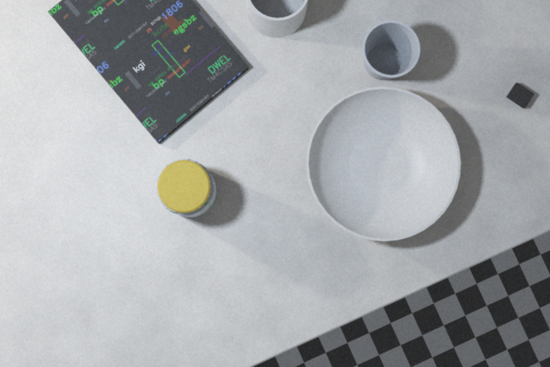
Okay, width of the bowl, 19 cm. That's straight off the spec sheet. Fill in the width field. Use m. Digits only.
0.19

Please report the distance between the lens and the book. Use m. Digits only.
1.43

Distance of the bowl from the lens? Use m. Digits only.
1.42

